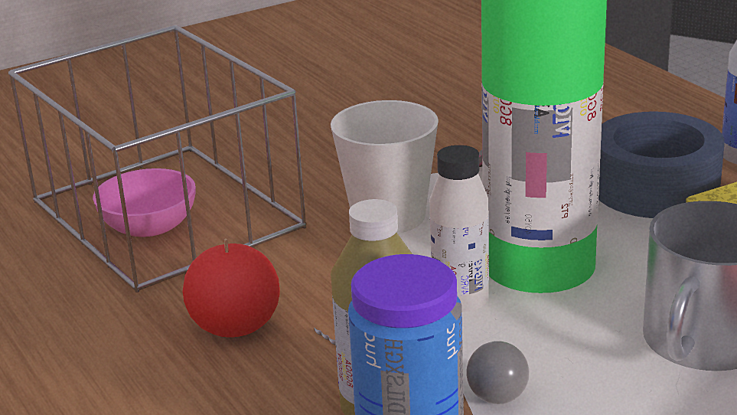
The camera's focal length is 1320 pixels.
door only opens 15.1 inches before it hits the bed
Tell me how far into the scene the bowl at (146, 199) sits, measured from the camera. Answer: roughly 45 inches
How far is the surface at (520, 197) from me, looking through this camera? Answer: roughly 38 inches
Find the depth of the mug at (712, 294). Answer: roughly 34.3 inches
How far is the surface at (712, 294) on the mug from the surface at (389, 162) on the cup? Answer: roughly 11.4 inches
